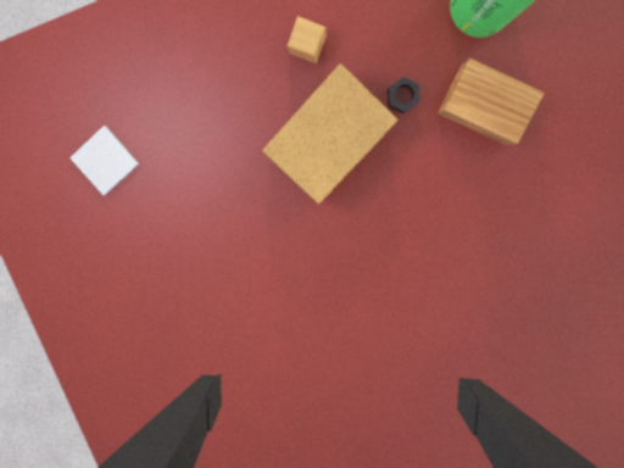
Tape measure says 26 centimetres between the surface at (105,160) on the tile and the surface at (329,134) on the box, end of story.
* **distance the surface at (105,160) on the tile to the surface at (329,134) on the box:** 26 centimetres
